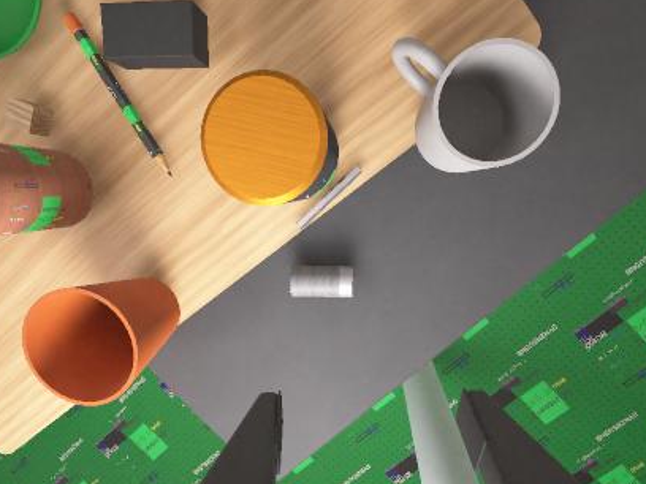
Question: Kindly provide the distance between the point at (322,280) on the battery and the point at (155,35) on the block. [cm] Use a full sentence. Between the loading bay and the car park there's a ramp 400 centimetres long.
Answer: The 3D distance between the point at (322,280) on the battery and the point at (155,35) on the block comes to 21.7 centimetres.

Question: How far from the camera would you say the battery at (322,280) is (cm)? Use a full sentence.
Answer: Seen from the camera, the battery at (322,280) lies at a depth of 33.6 centimetres.

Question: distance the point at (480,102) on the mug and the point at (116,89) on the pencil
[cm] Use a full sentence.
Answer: Measured in 3D, the distance from the point at (480,102) on the mug to the point at (116,89) on the pencil is 28.4 centimetres.

